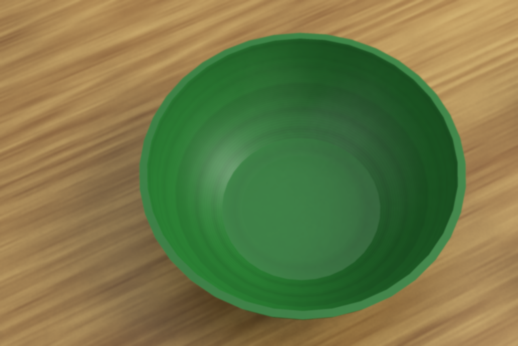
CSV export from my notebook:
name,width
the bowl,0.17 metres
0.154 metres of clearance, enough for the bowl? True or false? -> False
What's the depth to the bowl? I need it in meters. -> 0.521 metres
